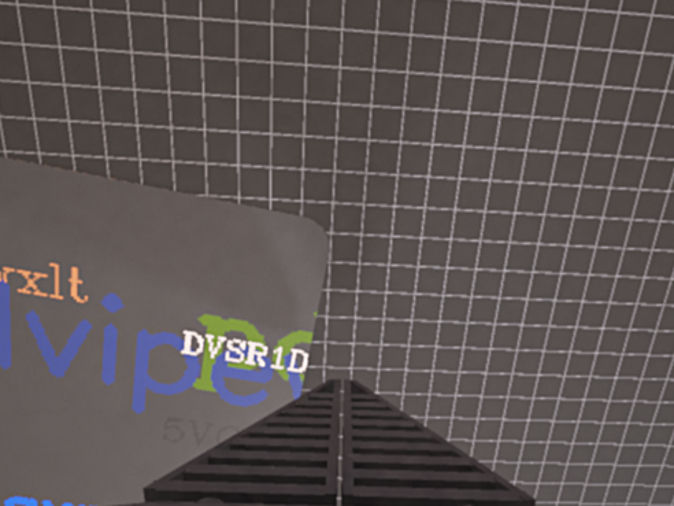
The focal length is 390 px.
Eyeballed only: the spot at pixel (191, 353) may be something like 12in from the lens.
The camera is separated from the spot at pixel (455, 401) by 4.9in.
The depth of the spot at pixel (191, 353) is 4.6in.
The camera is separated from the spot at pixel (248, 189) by 4.1in.
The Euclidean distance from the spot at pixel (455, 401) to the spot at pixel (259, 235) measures 3.2in.
